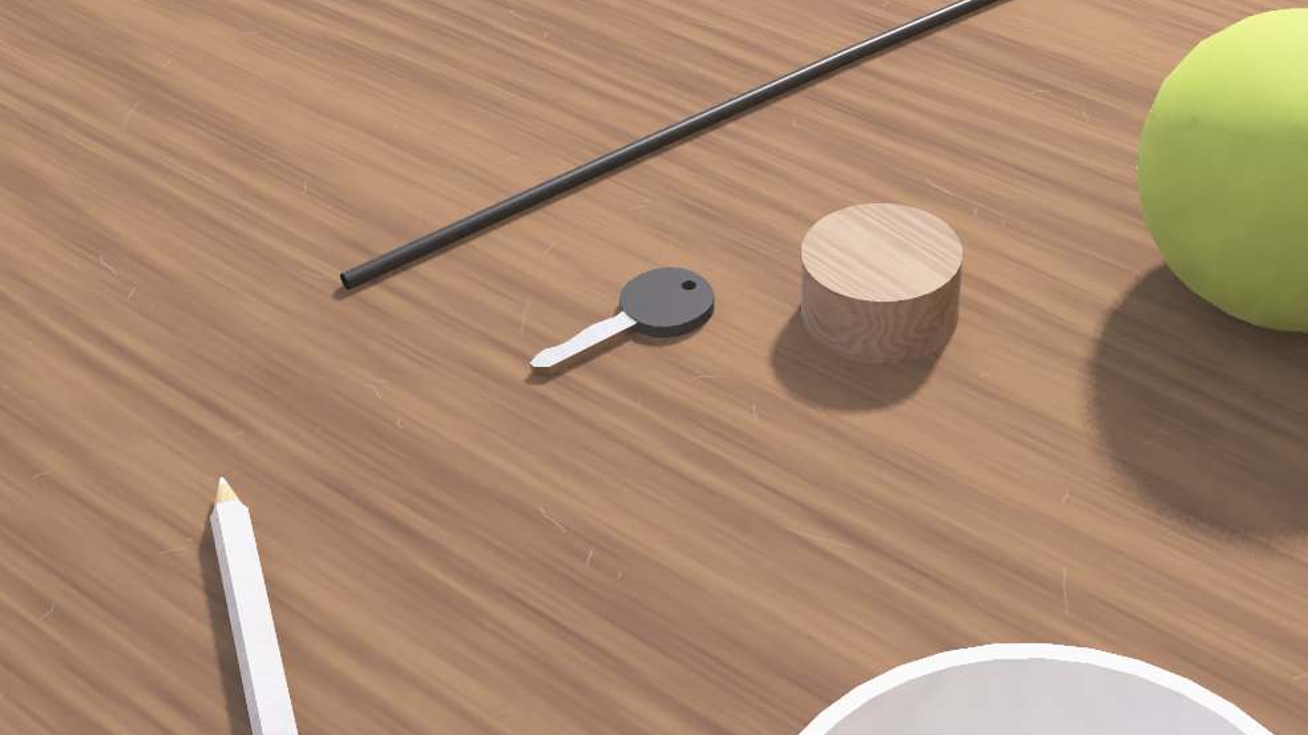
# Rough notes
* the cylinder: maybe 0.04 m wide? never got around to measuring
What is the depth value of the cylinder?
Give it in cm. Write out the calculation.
Physical size ≈ 3.9 cm
Opposite edges: (802, 283), (960, 283)
Size in the image = 960 - 802 = 158 px
Focal length ≈ 1890 px
Depth = focal length · physical size / size in the image = 1890 · 3.9 / 158 = 46.7 cm
